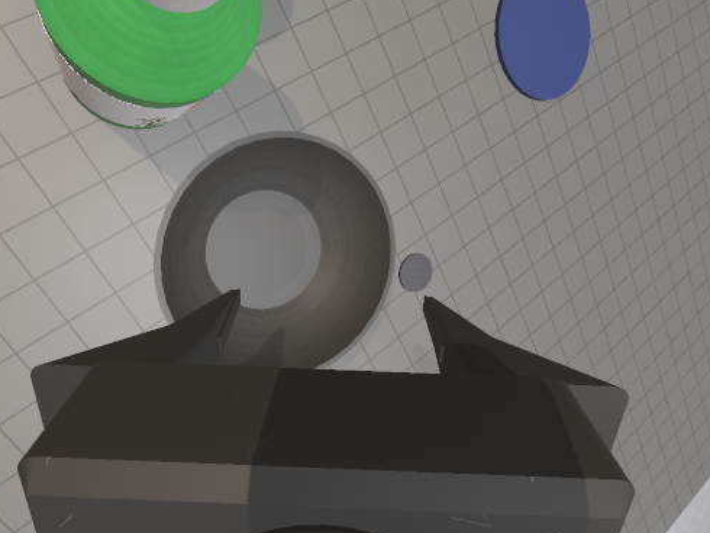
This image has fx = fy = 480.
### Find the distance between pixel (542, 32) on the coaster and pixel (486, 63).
5.3 centimetres

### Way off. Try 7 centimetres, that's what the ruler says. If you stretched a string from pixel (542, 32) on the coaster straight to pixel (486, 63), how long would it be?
7 centimetres

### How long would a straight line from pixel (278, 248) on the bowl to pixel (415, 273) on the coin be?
13 centimetres

